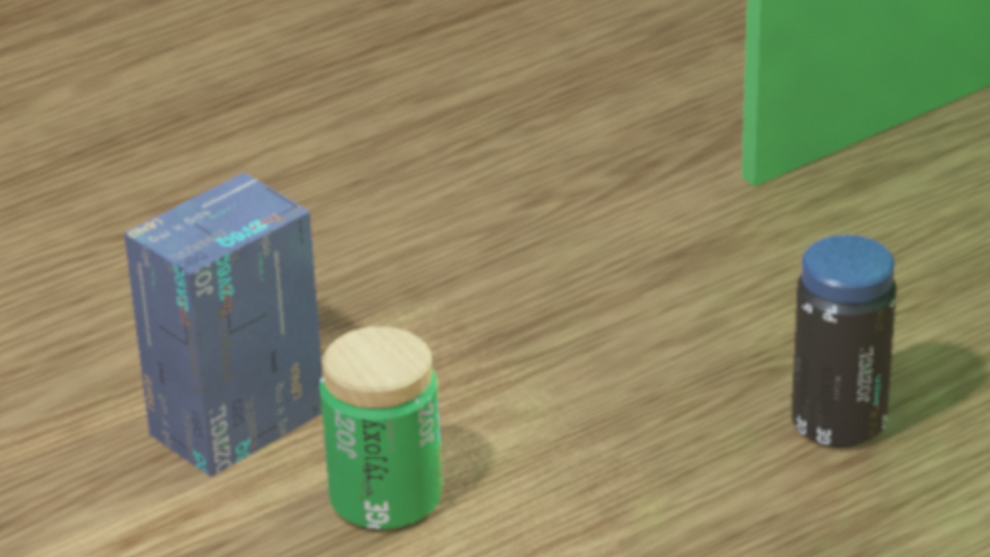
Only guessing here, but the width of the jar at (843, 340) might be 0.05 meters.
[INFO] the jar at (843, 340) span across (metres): 0.06
